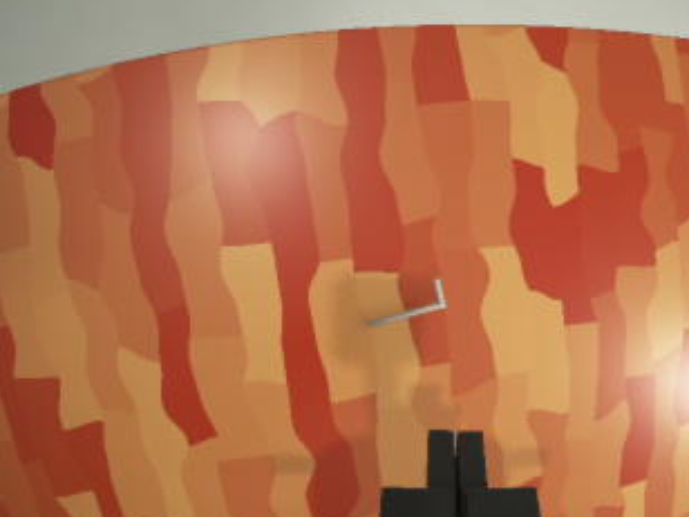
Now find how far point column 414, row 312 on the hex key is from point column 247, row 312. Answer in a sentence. The straight-line distance between point column 414, row 312 on the hex key and point column 247, row 312 is 7.8 centimeters.
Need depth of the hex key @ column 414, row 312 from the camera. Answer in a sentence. The distance from the camera to the hex key @ column 414, row 312 is 24.2 centimeters.
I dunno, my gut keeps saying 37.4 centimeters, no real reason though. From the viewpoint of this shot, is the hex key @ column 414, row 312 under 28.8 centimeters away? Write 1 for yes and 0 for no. 1
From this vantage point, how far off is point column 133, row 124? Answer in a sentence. The distance from the camera to point column 133, row 124 is 22.7 centimeters.
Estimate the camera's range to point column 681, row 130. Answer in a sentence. The camera is separated from point column 681, row 130 by 24.9 centimeters.
